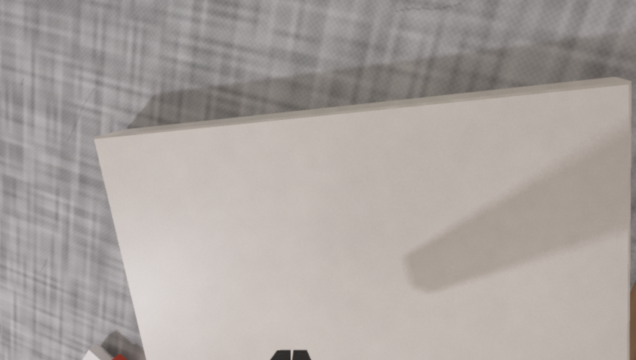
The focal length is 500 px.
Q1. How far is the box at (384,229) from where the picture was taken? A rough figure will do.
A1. 17 centimeters

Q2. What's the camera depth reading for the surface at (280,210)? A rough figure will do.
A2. 18 centimeters

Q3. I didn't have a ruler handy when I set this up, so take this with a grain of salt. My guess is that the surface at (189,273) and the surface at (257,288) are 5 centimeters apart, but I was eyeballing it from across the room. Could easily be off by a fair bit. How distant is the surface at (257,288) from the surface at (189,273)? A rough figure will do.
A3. 3 centimeters

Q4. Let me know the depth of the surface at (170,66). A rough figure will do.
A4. 20 centimeters

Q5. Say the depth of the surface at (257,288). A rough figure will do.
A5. 19 centimeters

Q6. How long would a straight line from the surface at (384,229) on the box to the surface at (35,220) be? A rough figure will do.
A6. 18 centimeters

